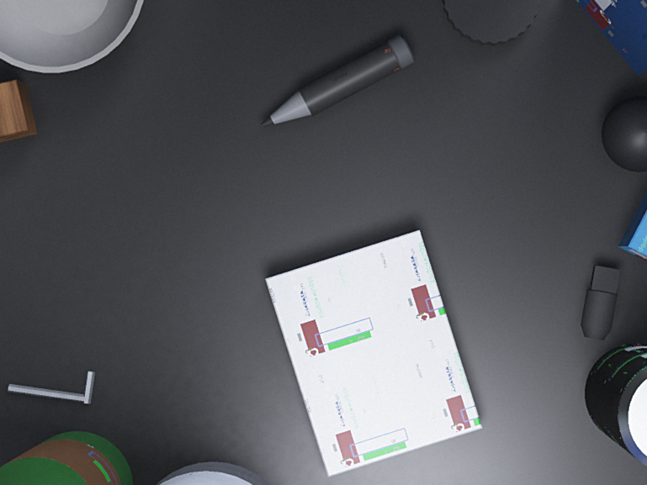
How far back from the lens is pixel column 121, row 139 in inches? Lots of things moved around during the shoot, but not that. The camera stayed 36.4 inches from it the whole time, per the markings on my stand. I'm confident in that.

36.4 inches

